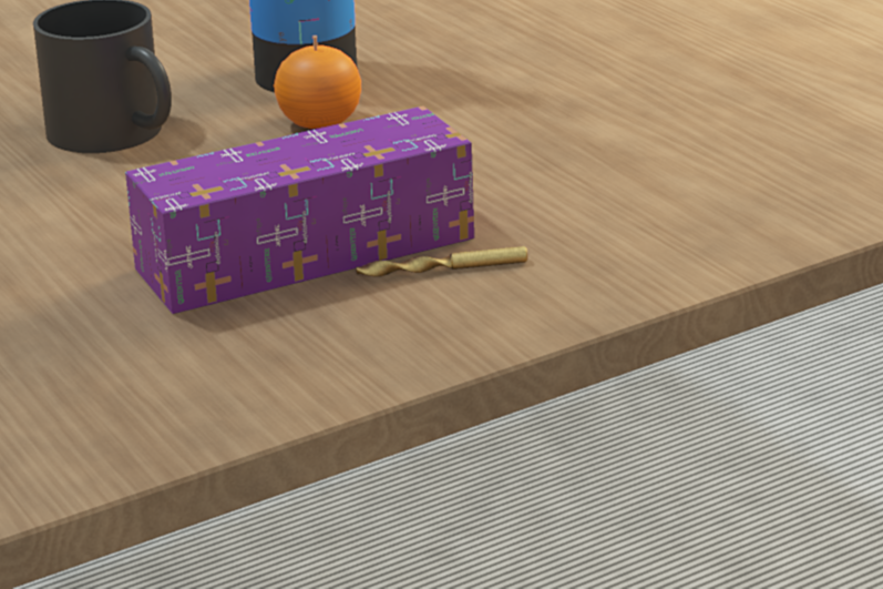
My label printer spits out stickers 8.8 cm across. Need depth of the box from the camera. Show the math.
Actual span ≈ 20.8 cm
Edges: (133, 246), (472, 171)
Span in pixels = sqrt((472 - 133)^2 + (246 - 171)^2) = 347 px
Focal length ≈ 2140 px
Distance = focal length * actual span / span in pixels = 2140 * 20.8 / 347 = 128.3 cm
